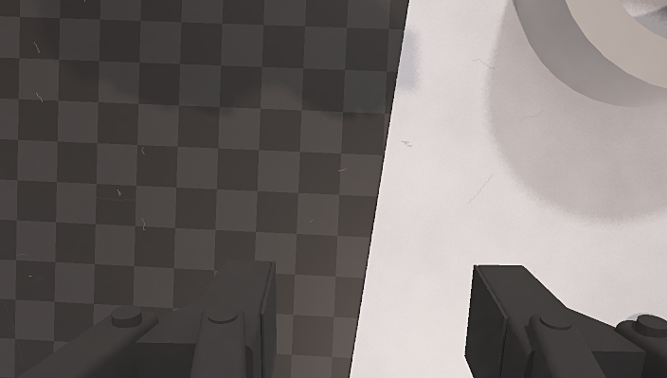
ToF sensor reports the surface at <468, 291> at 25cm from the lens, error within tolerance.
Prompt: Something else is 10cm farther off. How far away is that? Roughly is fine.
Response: It works out to 35cm.

